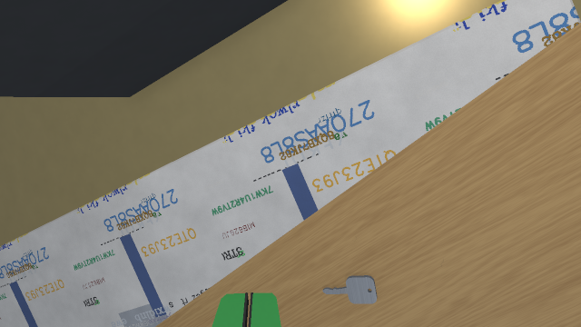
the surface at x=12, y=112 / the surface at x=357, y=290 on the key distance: 153 cm
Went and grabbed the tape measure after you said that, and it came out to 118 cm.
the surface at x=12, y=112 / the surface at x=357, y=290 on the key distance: 118 cm
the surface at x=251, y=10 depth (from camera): 70.5 cm
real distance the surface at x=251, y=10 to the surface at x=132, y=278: 55.7 cm
